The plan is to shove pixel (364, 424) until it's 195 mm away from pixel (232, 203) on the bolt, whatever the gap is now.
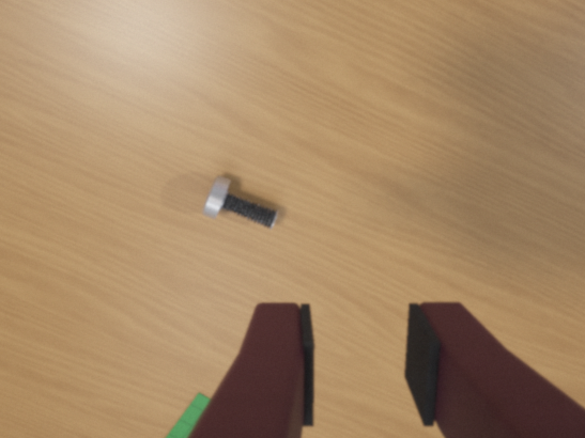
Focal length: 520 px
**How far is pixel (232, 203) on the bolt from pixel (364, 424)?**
170 mm

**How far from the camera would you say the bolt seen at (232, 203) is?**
271 mm

